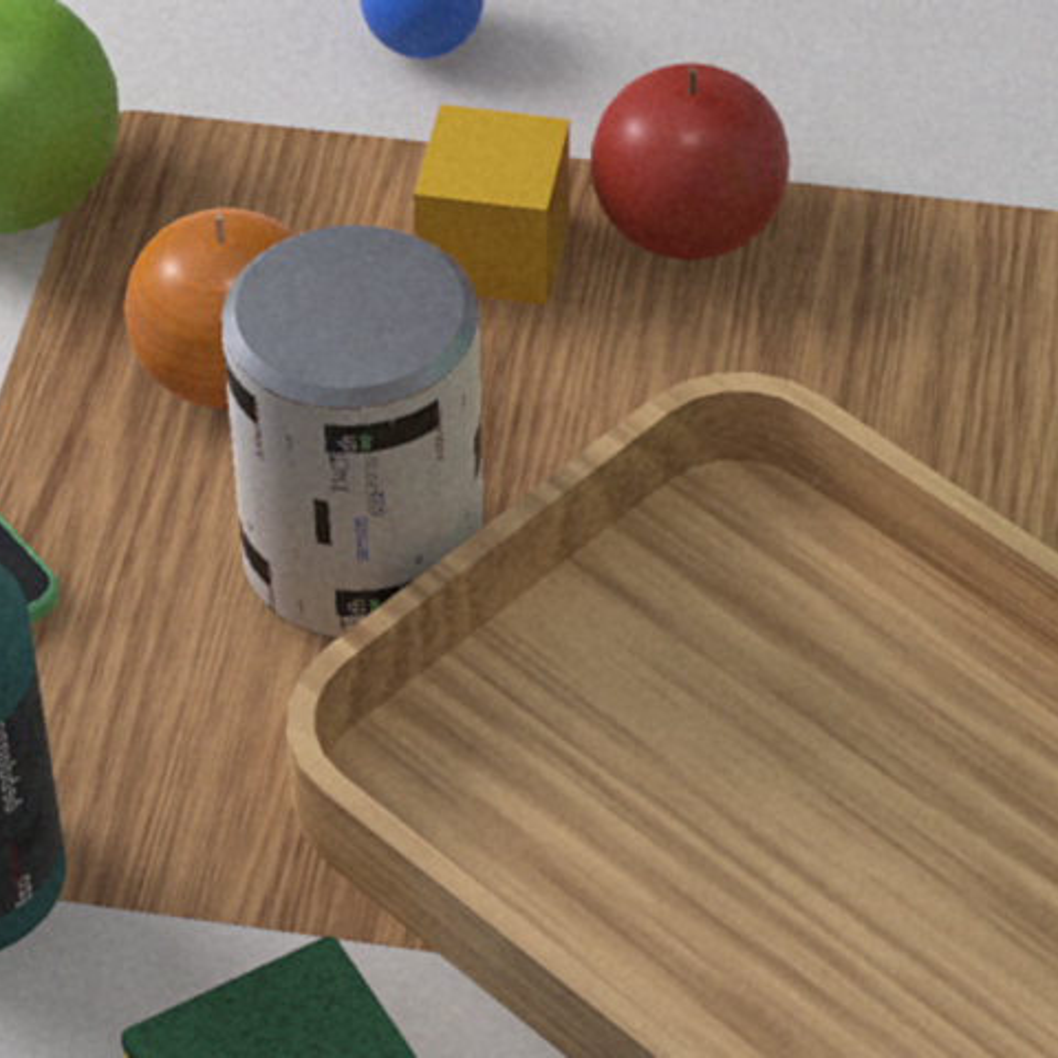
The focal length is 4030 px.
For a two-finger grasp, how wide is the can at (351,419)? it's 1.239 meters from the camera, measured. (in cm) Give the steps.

Distance ≈ 123.9 cm (from the question)
Edge pixels: (232, 436), (478, 425)
Span in the image = √((478 − 232)² + (436 − 425)²) = 246 px
Actual span = distance × span in the image / focal length = 123.9 × 246 / 4030 = 7.6 cm
